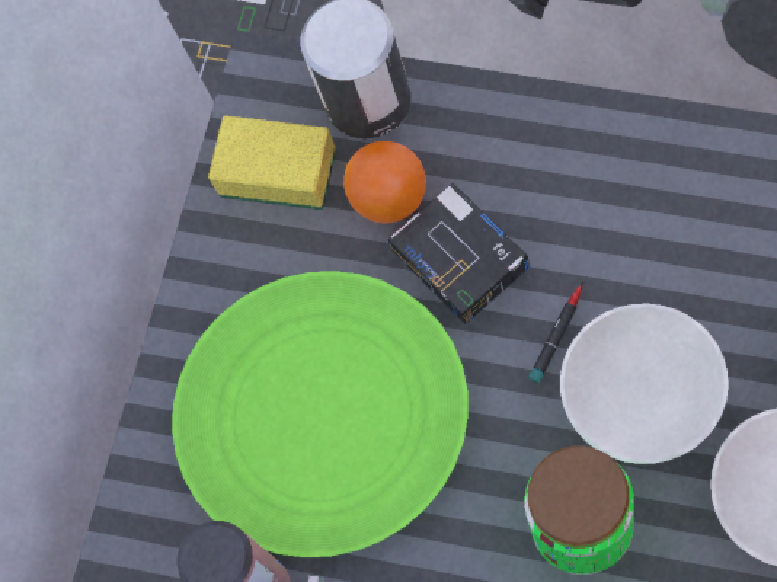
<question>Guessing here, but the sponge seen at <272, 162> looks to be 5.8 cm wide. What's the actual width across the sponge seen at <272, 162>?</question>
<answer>Approximately 6.7 cm.</answer>
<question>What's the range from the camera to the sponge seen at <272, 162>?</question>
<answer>About 125 cm.</answer>
